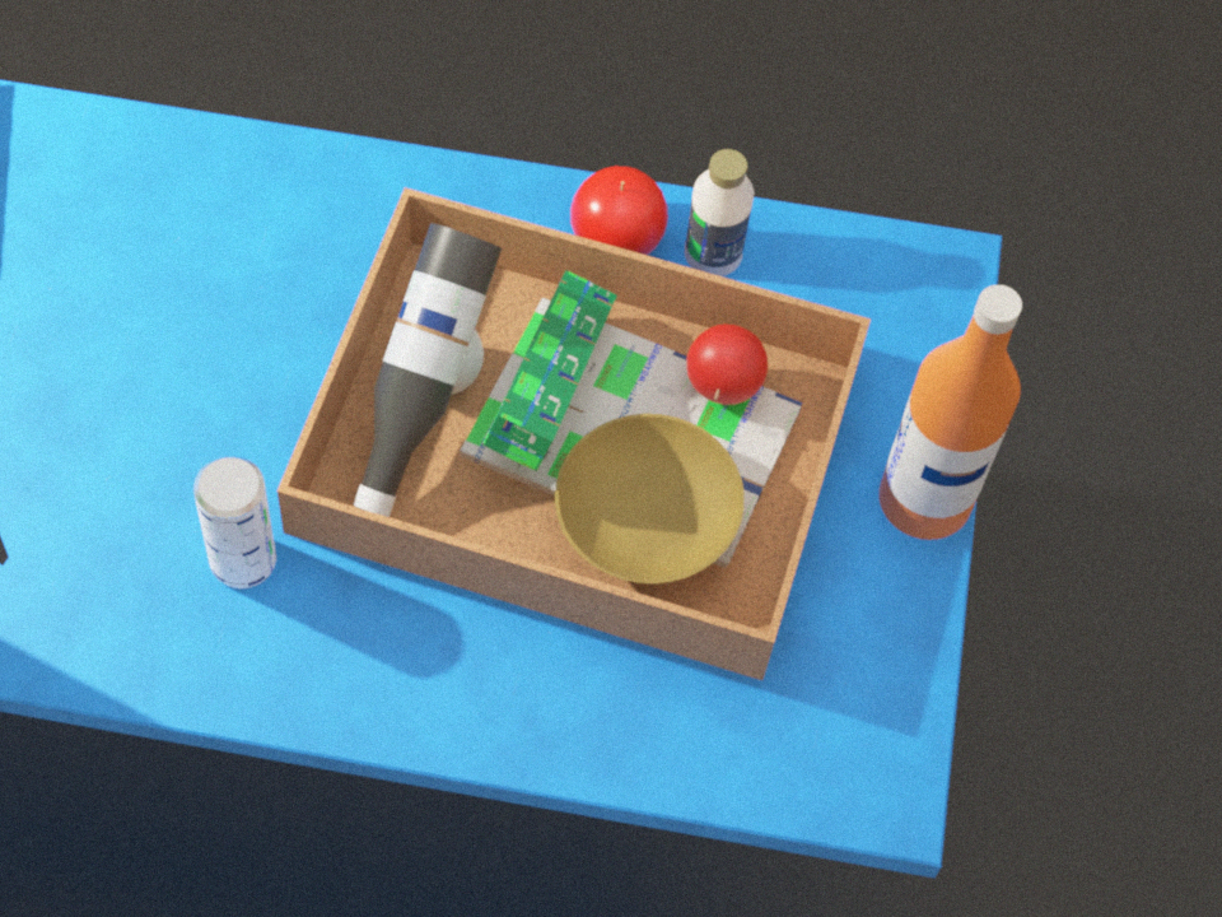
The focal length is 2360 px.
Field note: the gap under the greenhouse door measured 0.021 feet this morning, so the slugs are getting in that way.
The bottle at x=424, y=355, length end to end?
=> 0.8 feet
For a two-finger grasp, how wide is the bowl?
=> 0.5 feet
